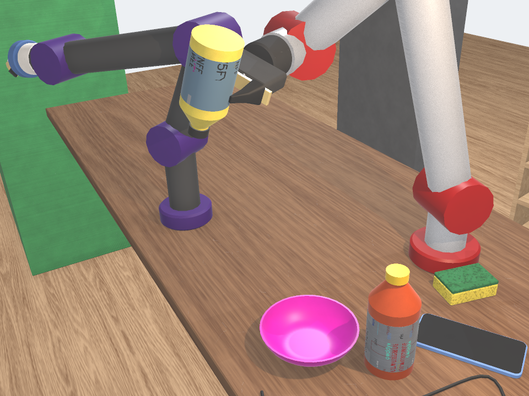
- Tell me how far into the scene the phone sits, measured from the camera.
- About 802 millimeters.
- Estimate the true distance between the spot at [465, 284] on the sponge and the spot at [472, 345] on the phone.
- About 121 millimeters.
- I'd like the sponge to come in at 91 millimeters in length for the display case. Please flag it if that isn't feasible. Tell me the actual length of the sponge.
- About 95 millimeters.
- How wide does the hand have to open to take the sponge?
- About 62 millimeters.
